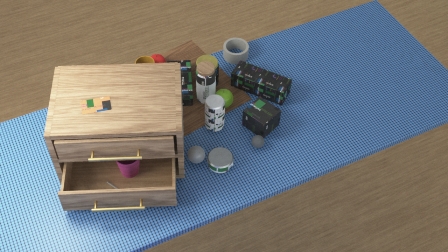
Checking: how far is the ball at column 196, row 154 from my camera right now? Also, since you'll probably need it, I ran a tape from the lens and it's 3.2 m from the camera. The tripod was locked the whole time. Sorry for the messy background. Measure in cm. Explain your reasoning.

Depth: about 320.0 cm (given)
There's nothing to calculate: the depth is 320.0 cm.
